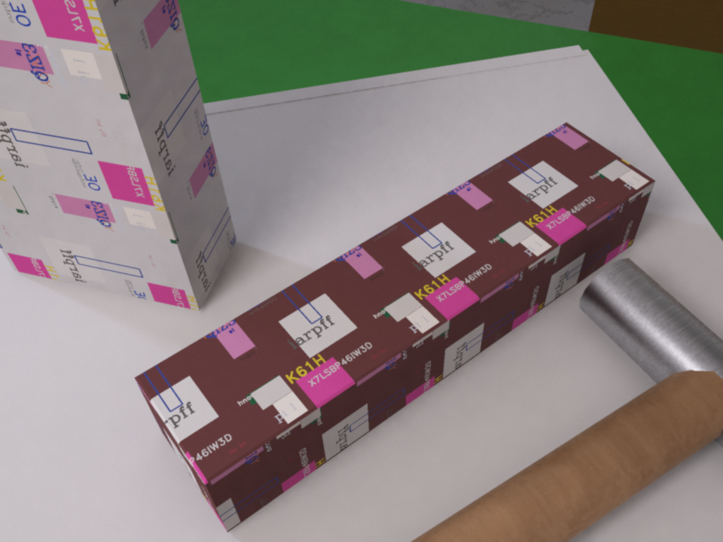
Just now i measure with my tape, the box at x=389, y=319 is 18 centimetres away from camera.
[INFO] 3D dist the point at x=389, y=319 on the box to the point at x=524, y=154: 7 centimetres
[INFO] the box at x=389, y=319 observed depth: 18 centimetres
